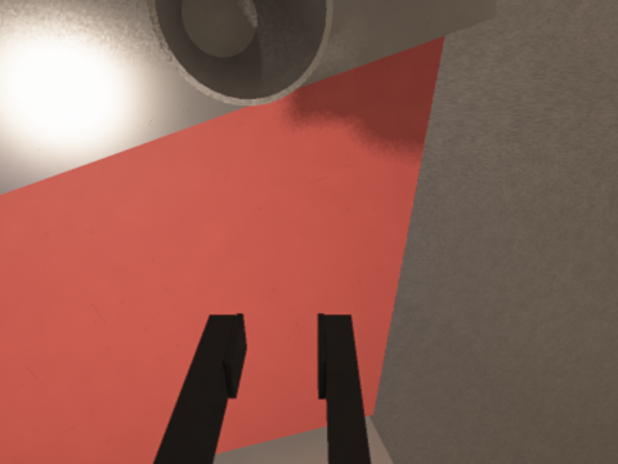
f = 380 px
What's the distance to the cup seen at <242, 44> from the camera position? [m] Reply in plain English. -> 0.271 metres, roughly.
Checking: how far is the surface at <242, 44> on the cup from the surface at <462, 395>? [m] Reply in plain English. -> The distance is about 2.448 metres.
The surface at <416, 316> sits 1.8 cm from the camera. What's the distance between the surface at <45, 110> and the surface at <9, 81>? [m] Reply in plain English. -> That's roughly 0.024 metres.
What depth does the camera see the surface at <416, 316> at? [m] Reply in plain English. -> Roughly 1.815 metres. The 1.8 cm figure must have the wrong number or unit.
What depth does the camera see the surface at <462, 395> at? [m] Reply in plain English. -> Roughly 2.249 metres from the viewpoint.
